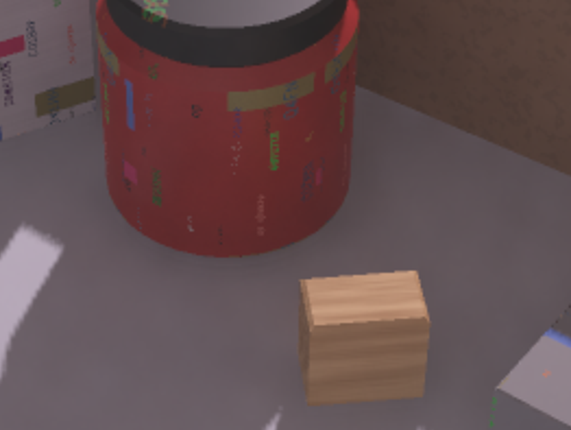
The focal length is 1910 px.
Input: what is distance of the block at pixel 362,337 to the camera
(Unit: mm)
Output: 559
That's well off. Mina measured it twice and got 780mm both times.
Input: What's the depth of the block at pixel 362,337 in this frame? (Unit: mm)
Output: 780
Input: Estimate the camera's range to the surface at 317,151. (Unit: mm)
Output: 839
